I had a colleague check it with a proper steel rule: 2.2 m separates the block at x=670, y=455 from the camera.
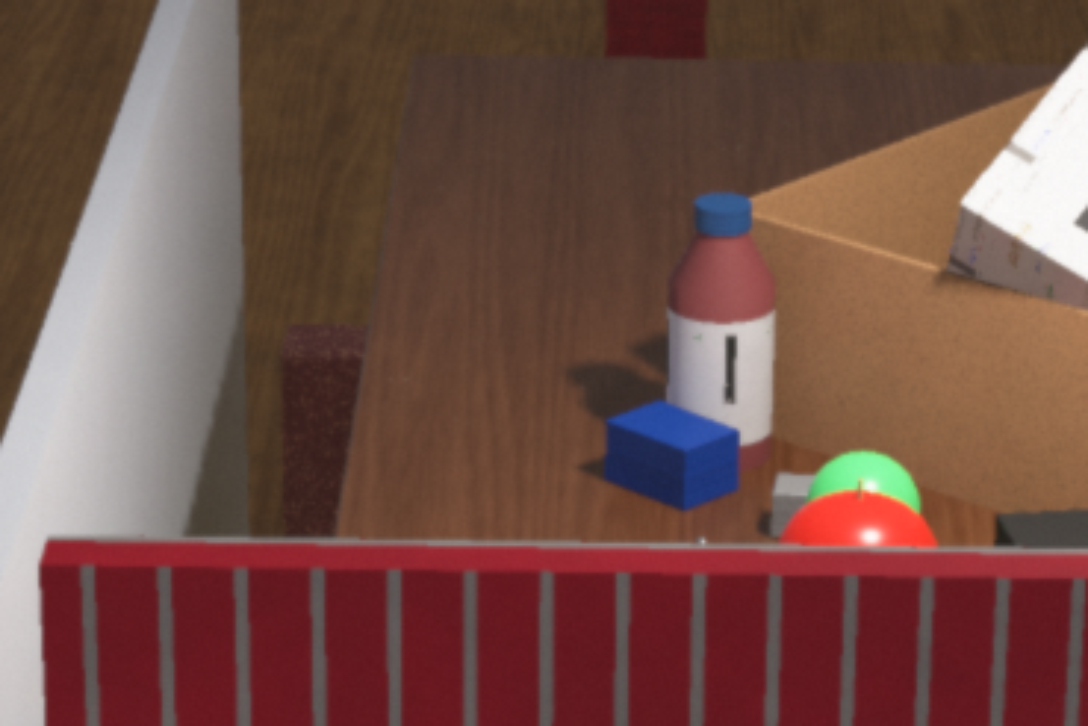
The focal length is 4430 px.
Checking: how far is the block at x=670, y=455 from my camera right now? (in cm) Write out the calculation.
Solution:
Distance from the camera ≈ 220.0 cm (as stated)
No estimate is needed, so the answer is 220.0 cm.
